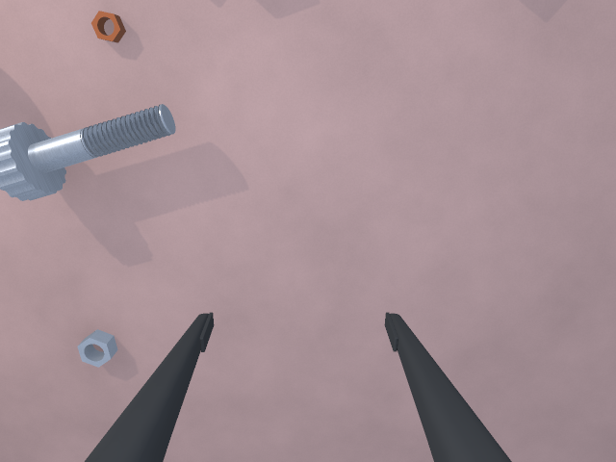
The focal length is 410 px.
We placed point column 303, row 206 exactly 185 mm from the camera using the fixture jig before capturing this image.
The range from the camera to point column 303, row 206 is 185 mm.
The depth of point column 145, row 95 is 172 mm.
